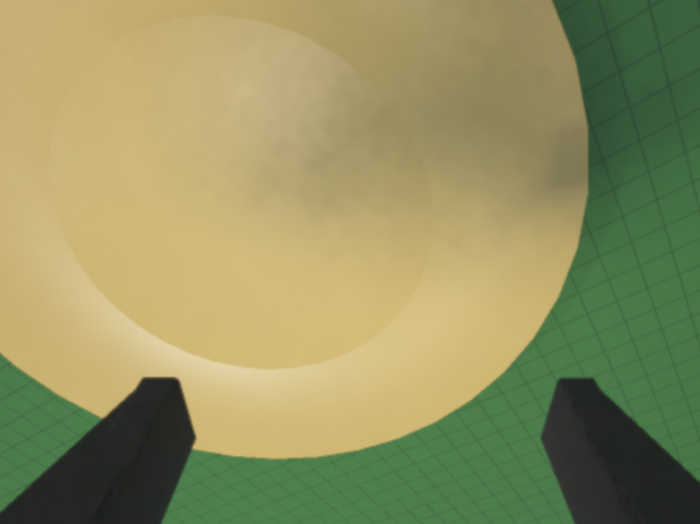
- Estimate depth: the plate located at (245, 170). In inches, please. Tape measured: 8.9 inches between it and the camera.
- 8.9 inches.
